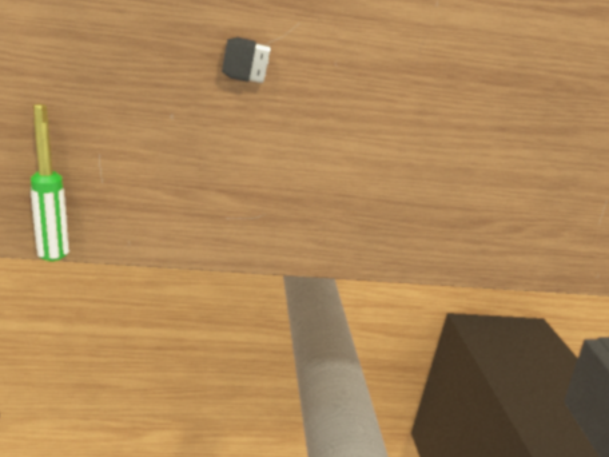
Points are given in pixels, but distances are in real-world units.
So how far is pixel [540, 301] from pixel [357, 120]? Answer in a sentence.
The Euclidean distance from pixel [540, 301] to pixel [357, 120] measures 132 centimeters.

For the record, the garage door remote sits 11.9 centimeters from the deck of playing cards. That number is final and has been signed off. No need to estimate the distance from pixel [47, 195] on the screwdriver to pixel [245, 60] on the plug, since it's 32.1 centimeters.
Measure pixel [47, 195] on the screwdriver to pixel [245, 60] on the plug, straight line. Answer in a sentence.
A string stretched from pixel [47, 195] on the screwdriver to pixel [245, 60] on the plug would measure 32.1 centimeters.

